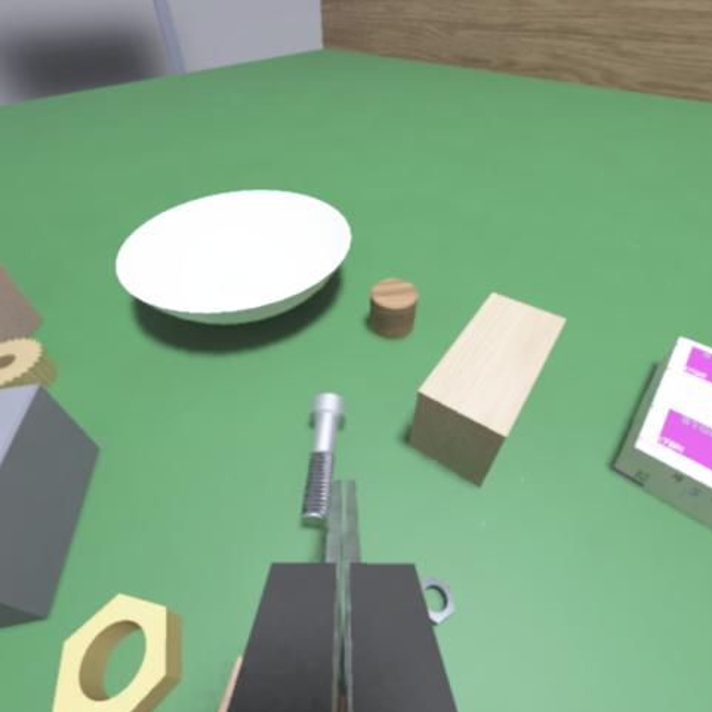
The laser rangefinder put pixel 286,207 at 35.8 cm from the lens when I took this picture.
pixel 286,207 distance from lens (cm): 35.8
